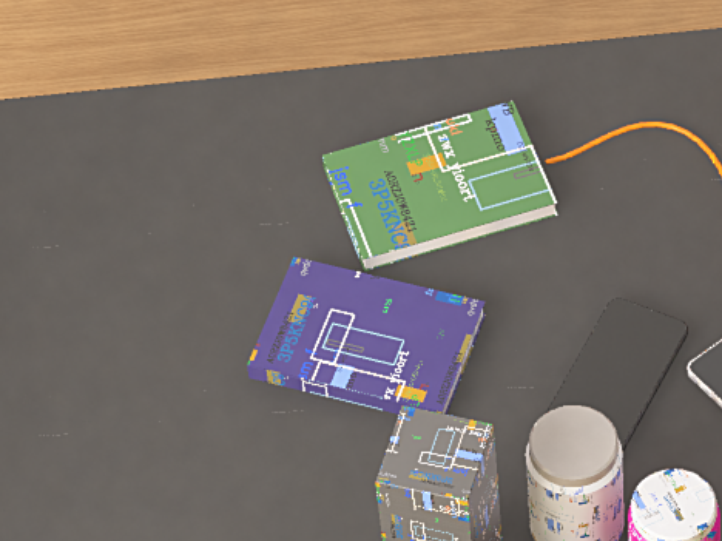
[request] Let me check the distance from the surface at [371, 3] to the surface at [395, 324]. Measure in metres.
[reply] 1.36
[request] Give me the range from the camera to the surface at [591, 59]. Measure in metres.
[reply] 3.48
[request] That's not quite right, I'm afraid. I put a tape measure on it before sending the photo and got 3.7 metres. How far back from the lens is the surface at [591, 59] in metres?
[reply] 3.7
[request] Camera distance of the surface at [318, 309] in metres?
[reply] 3.52
